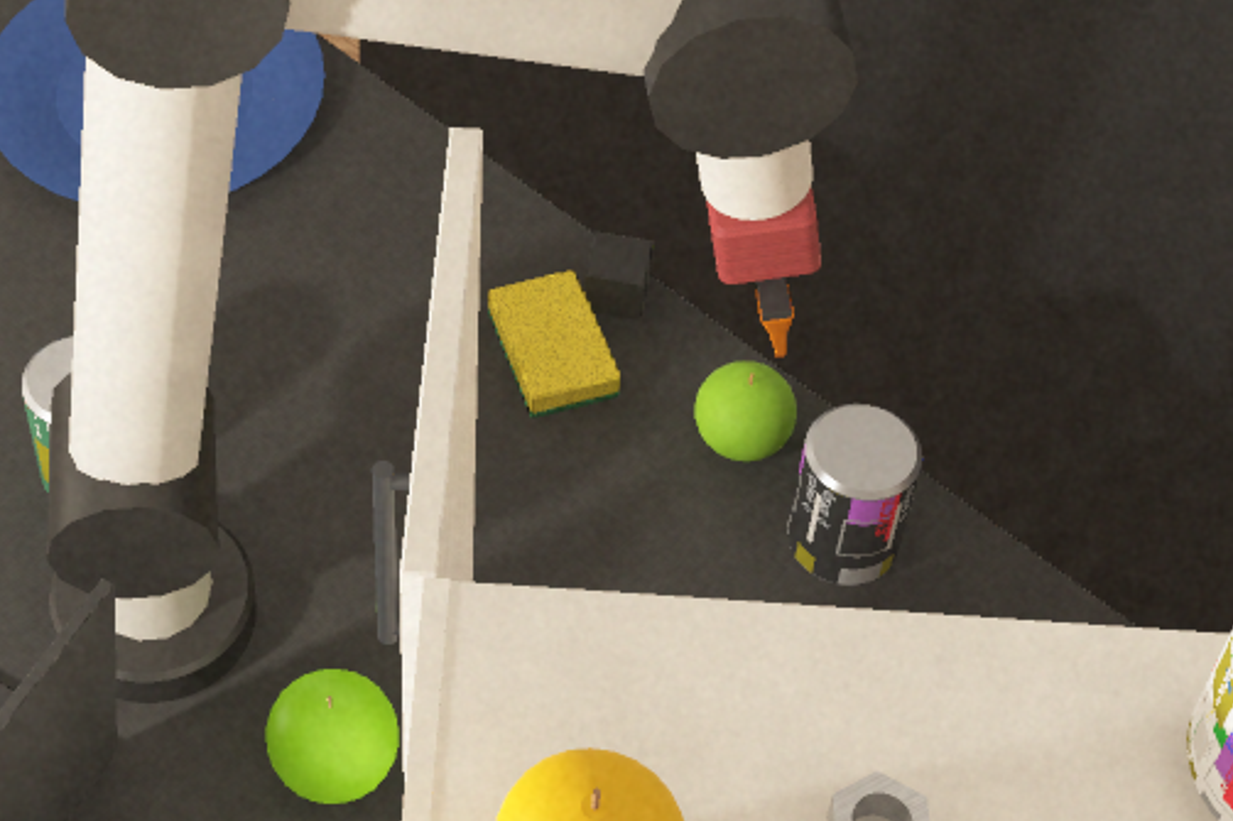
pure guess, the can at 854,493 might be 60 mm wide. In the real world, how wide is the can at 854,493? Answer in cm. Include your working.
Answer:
Distance ≈ 154.8 cm
Opposite edges: (798, 480), (907, 507)
Apparent size = √((907 − 798)² + (507 − 480)²) = 112 px
Focal length ≈ 2450 px
Physical size = distance × apparent size ÷ focal length = 154.8 × 112 ÷ 2450 = 7.1 cm
